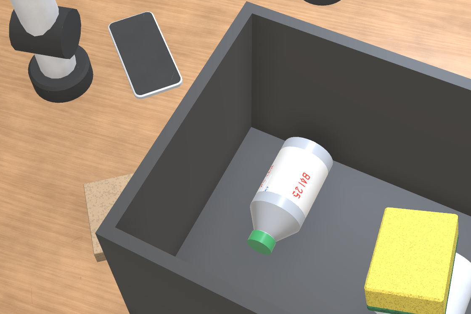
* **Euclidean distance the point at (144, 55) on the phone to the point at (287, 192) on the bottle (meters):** 0.314
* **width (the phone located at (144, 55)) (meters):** 0.069
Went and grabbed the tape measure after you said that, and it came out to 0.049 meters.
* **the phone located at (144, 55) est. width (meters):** 0.049
